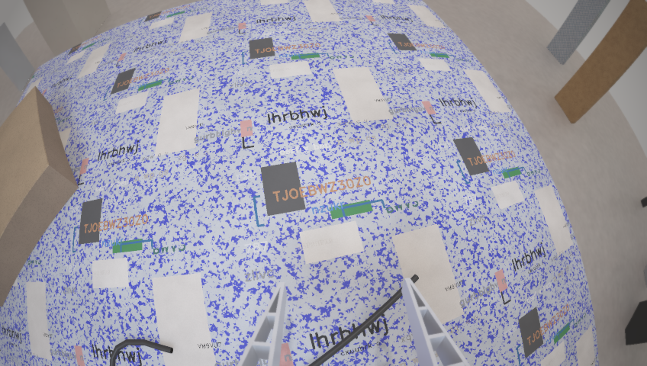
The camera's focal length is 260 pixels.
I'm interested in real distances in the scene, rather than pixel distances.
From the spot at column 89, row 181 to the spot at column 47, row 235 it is 8.2 cm.
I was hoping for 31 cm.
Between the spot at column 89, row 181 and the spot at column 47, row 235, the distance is 8.2 cm.
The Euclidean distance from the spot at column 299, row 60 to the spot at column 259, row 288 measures 24 cm.
